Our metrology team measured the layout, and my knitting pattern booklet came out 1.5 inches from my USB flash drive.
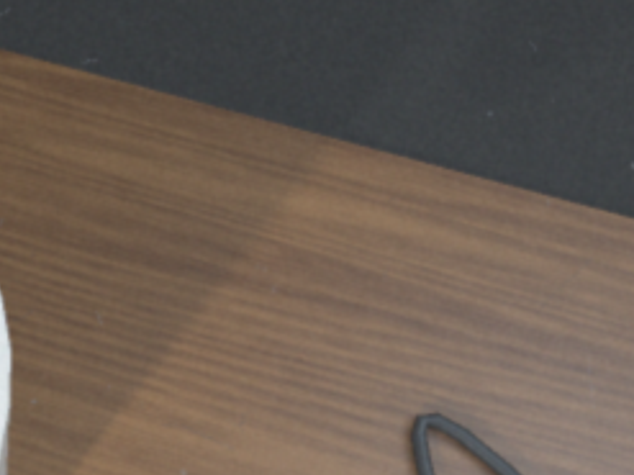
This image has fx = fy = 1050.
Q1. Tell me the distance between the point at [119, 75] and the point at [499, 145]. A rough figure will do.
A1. 4 inches

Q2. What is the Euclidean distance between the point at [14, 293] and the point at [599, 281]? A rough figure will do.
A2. 6 inches

